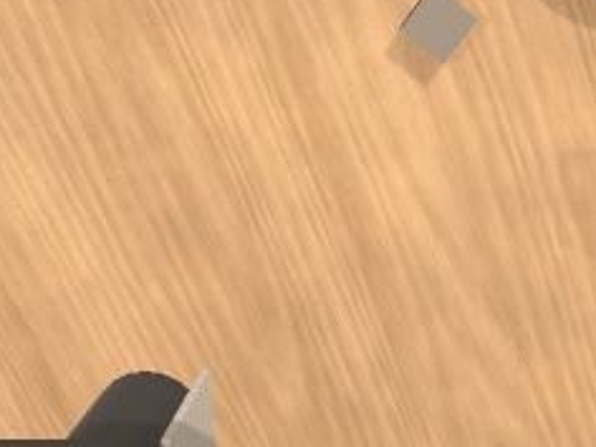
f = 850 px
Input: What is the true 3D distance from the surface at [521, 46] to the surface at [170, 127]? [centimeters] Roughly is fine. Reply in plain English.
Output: The surface at [521, 46] and the surface at [170, 127] are 16 cm apart.
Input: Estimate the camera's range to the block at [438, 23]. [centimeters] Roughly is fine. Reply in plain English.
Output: The distance from the camera to the block at [438, 23] is 34 cm.
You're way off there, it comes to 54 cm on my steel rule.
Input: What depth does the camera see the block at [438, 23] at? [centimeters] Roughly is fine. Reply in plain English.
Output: The camera depth at the block at [438, 23] is 54 cm.
